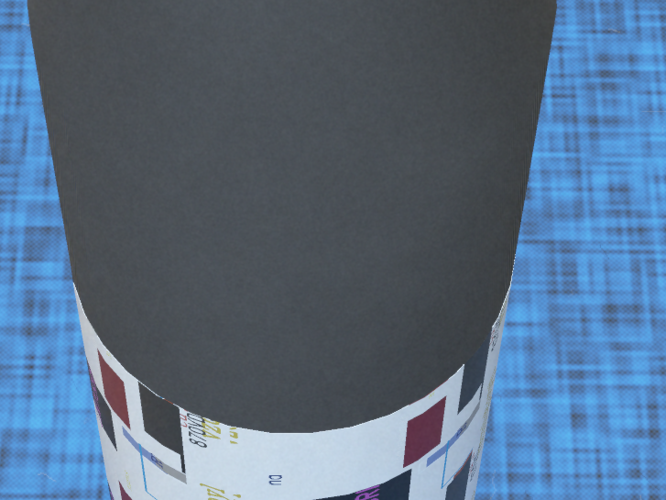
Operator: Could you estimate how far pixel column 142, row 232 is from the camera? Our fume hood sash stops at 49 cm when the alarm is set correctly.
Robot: 35.6 cm.
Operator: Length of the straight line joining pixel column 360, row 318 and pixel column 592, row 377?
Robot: 22.7 cm.
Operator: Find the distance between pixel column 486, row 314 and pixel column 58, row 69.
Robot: 10.2 cm.
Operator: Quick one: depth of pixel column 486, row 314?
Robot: 40.4 cm.
